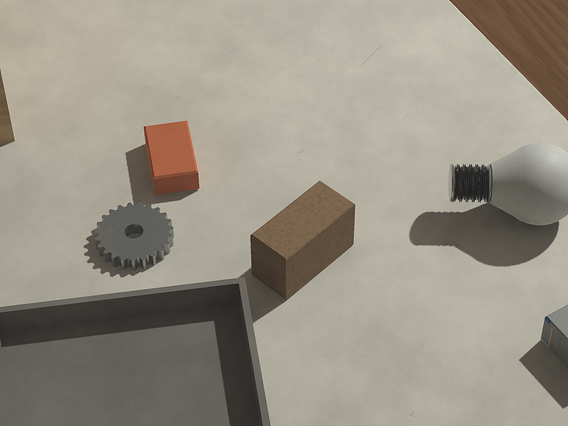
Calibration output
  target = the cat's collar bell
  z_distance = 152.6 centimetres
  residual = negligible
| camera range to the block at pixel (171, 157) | 98.7 centimetres |
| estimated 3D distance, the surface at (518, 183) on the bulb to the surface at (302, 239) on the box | 14.4 centimetres |
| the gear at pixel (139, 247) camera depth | 94.6 centimetres |
